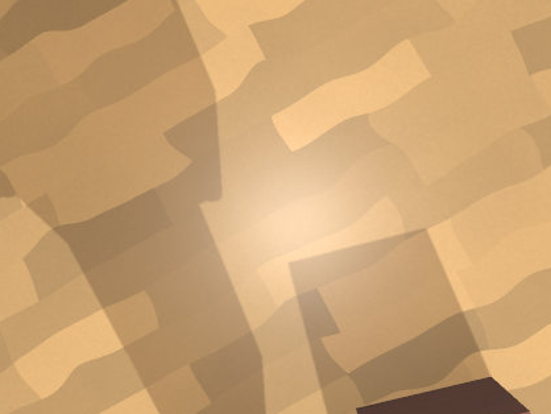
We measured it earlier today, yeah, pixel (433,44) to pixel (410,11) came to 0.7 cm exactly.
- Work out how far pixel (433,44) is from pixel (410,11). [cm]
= 0.7
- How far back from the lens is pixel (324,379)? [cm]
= 12.1
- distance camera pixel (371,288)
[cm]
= 12
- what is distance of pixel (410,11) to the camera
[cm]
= 11.8
